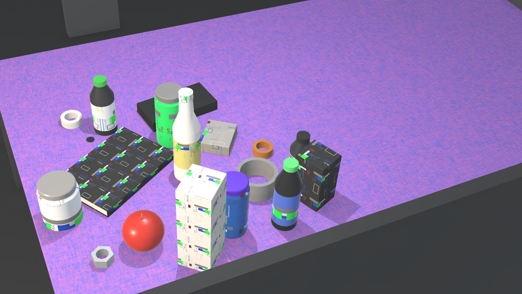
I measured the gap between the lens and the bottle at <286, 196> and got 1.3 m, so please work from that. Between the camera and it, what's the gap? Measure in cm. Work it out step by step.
Depth ~ 130.0 cm (as stated)
No estimate is needed, so the answer is 130.0 cm.
